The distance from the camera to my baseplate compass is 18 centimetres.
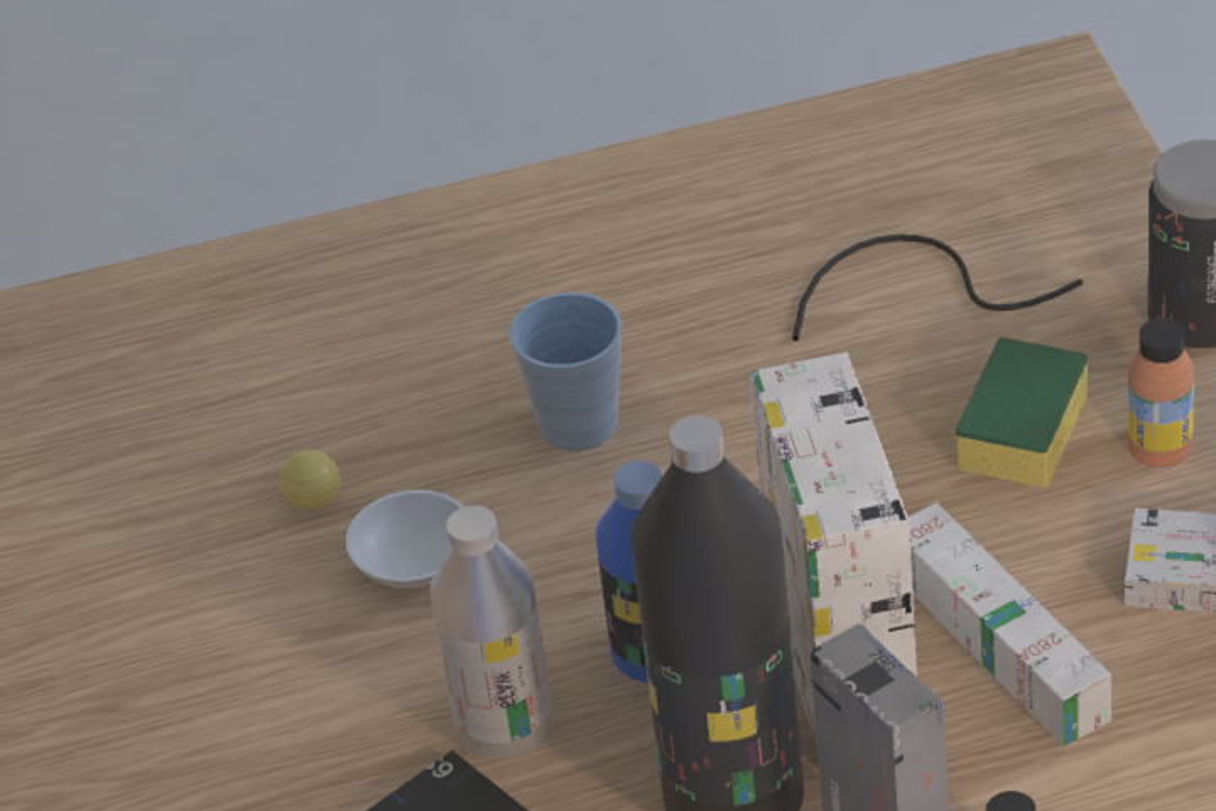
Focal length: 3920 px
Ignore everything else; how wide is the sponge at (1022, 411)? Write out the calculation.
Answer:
Depth ≈ 263.5 cm
Edge pixels: (974, 390), (1069, 432)
Size in the image = √((1069 − 974)² + (432 − 390)²) = 104 px
True size = depth × size in the image ÷ focal length = 263.5 × 104 ÷ 3920 = 7.0 cm
